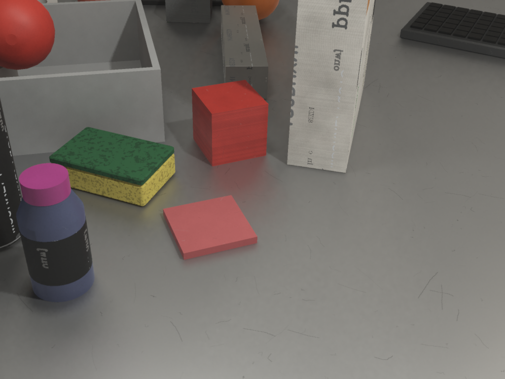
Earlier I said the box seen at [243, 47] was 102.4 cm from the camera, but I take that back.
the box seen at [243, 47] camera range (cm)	71.5
